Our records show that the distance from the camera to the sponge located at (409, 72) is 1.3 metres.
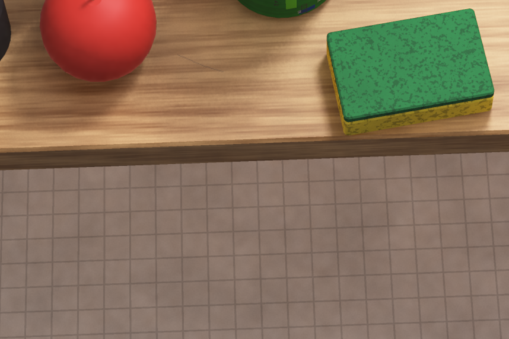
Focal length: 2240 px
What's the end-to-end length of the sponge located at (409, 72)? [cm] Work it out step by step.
Depth ≈ 130.0 cm (from the question)
Opposite edges: (333, 84), (486, 58)
Apparent span = √((486 - 333)² + (84 - 58)²) = 155 px
Real span = depth × apparent span / focal length = 130.0 × 155 / 2240 = 9.0 cm
